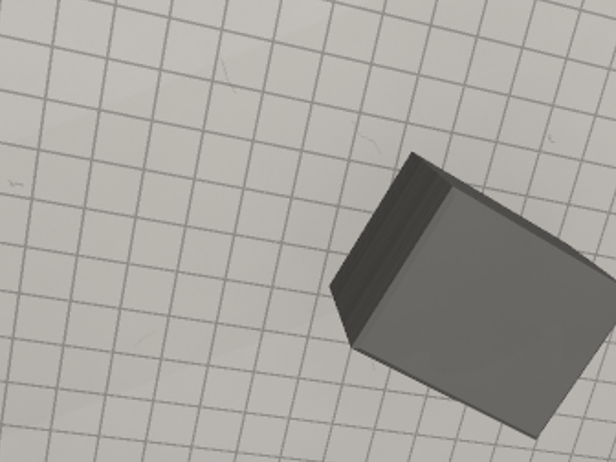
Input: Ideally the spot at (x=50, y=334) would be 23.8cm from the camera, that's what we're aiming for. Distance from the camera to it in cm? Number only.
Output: 20.6
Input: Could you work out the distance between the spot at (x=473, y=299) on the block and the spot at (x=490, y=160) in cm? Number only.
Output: 4.9
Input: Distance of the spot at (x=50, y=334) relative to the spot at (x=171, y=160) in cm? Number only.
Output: 5.4
